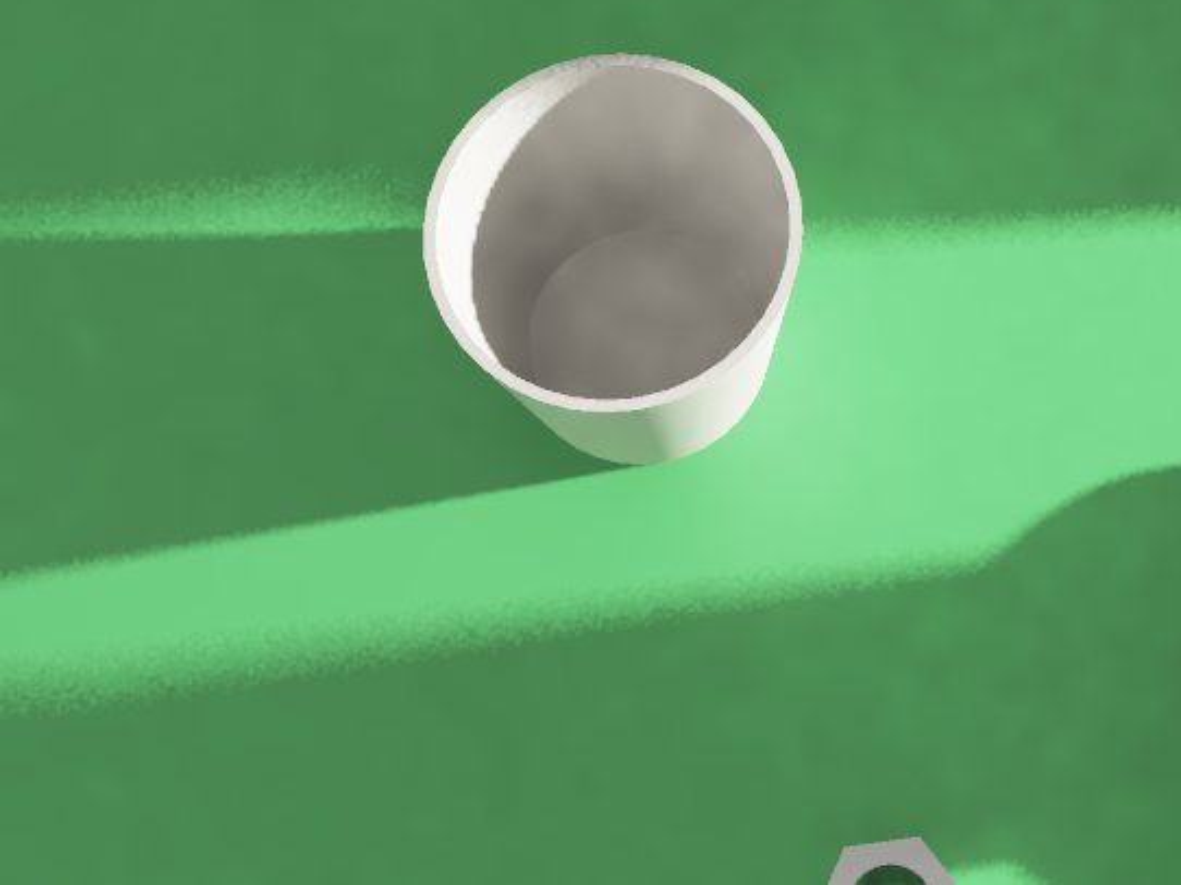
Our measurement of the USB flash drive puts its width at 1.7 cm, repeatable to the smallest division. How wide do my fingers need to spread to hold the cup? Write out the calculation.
Depth ≈ 161.6 cm
Edges: (431, 196), (785, 305)
Apparent size = √((785 − 431)² + (305 − 196)²) = 370 px
Focal length ≈ 6580 px
Physical size = depth × apparent size ÷ focal length = 161.6 × 370 ÷ 6580 = 9.1 cm
